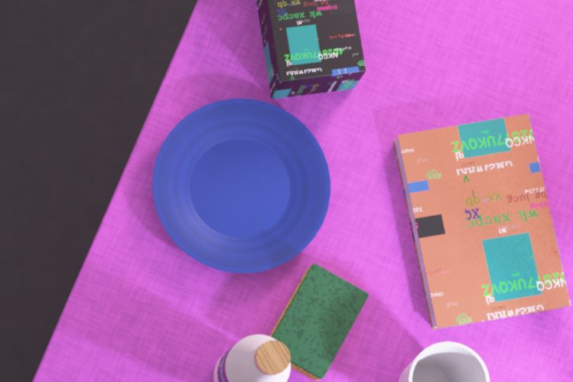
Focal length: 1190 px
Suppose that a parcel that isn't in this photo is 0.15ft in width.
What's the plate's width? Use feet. 0.6ft
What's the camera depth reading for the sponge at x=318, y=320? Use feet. 4.1ft
